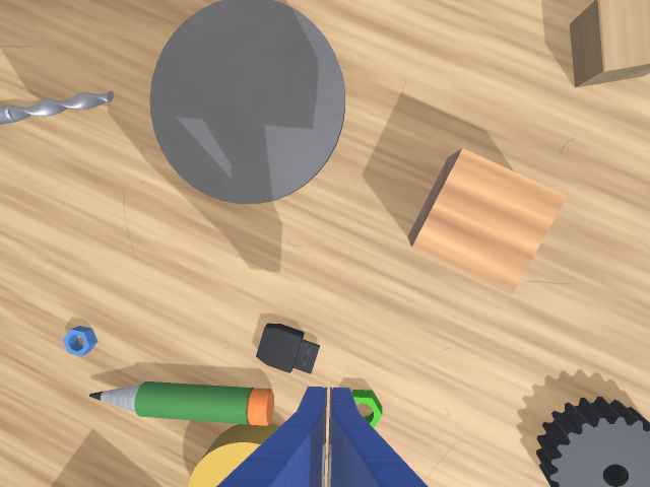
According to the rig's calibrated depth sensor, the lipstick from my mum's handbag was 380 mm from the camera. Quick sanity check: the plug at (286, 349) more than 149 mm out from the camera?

yes

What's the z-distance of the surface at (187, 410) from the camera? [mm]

206 mm

